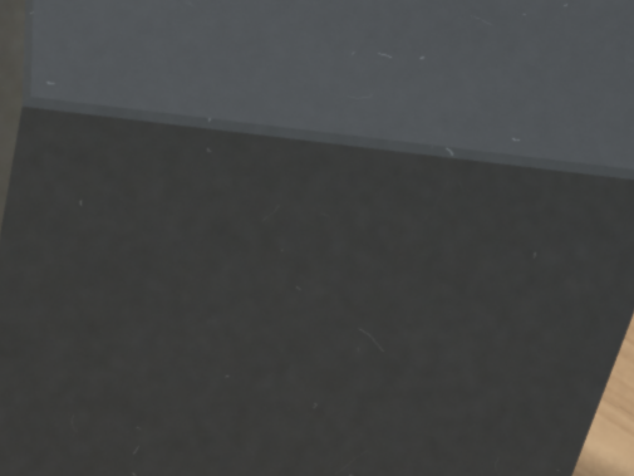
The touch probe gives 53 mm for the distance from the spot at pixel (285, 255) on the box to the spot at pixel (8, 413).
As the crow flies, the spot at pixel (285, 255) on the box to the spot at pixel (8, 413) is 53 mm.
